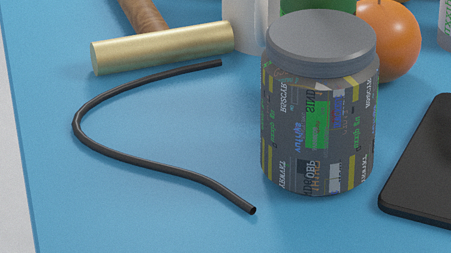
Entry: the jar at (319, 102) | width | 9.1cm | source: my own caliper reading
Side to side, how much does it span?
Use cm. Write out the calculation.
True size = 9.1 cm (given)
There's nothing to calculate: the width is 9.1 cm.
